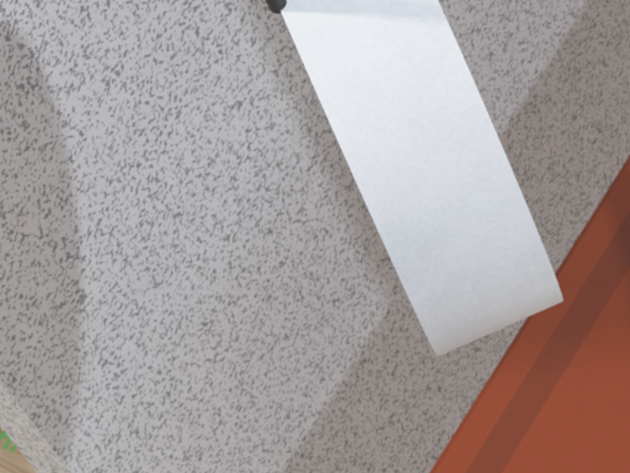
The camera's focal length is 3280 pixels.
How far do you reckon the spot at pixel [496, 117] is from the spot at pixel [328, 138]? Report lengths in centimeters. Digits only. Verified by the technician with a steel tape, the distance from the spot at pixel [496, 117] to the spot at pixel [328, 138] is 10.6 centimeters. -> 10.6
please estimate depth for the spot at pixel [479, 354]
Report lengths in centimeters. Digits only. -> 107.7
